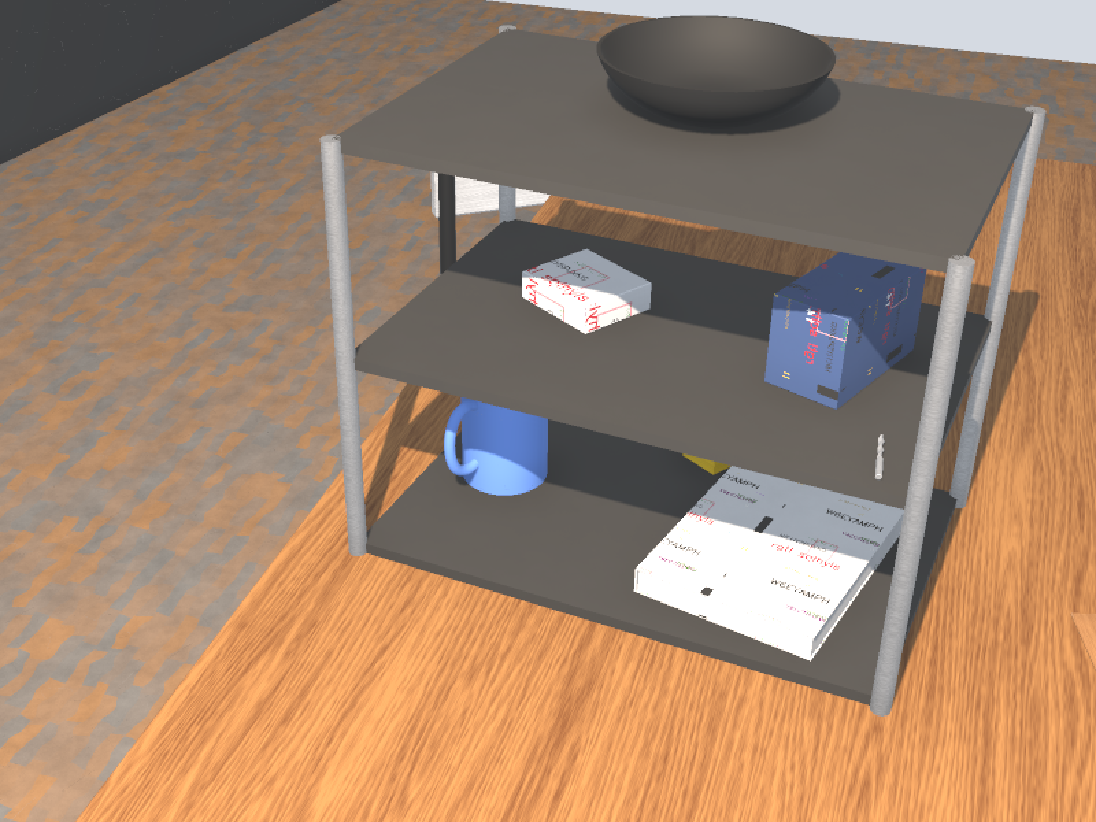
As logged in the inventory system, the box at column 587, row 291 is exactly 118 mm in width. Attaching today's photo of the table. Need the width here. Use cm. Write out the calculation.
Actual size = 11.8 cm (from the question)
Answer: 11.8 cm
